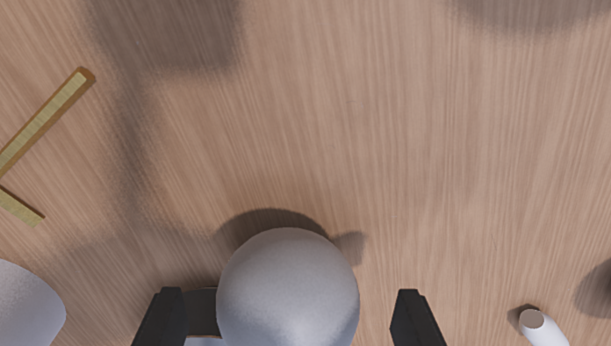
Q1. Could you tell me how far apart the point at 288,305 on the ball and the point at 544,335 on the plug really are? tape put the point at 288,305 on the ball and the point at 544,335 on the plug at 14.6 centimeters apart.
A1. 14.6 centimeters.

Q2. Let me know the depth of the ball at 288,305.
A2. 10 centimeters.

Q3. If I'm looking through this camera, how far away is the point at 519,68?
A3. 11.2 centimeters.

